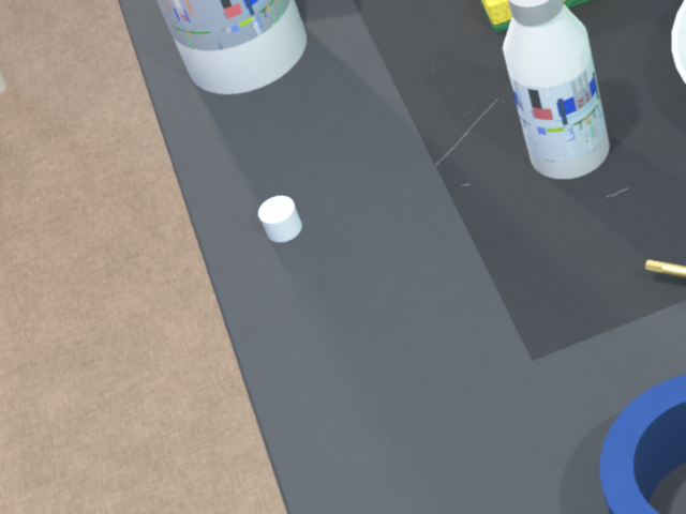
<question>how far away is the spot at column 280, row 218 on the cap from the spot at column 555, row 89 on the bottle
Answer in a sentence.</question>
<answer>Measured point to point, the spot at column 555, row 89 on the bottle and the spot at column 280, row 218 on the cap are 189 mm apart.</answer>
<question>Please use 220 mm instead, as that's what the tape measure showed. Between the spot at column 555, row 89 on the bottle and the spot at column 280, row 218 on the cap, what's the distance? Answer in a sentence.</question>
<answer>Measured point to point, the spot at column 555, row 89 on the bottle and the spot at column 280, row 218 on the cap are 220 mm apart.</answer>
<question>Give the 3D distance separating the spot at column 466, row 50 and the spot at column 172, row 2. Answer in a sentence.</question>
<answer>The straight-line distance between the spot at column 466, row 50 and the spot at column 172, row 2 is 232 mm.</answer>
